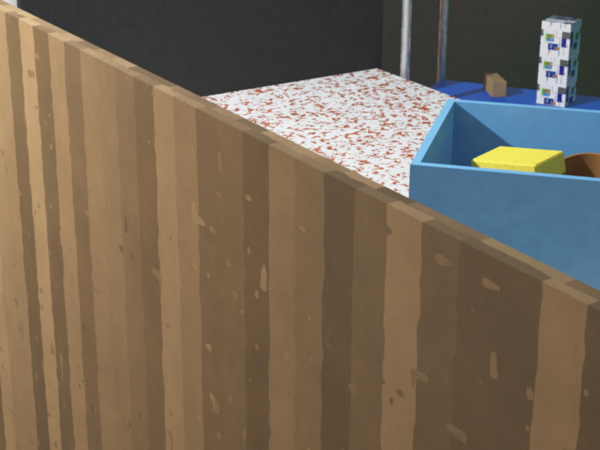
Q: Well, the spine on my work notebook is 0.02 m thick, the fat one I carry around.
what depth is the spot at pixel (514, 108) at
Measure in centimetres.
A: Approximately 187.1 centimetres.
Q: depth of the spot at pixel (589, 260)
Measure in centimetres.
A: Approximately 161.6 centimetres.
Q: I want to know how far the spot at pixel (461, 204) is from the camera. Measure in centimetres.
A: Approximately 163.3 centimetres.
